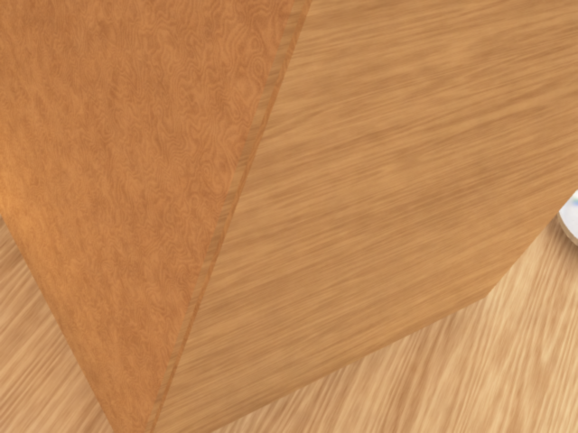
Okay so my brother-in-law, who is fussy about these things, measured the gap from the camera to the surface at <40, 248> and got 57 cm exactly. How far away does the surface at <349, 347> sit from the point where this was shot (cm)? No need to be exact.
The depth is 60 cm.
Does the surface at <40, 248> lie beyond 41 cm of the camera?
yes
